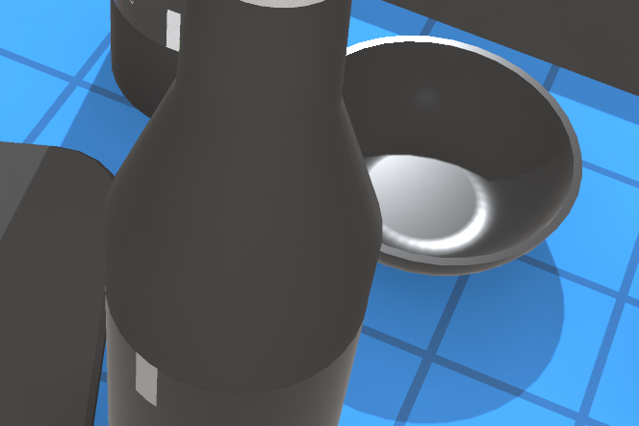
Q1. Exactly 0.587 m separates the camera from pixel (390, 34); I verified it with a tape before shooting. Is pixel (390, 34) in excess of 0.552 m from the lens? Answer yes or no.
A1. Yes

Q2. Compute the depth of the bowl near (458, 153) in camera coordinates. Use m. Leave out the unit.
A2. 0.542

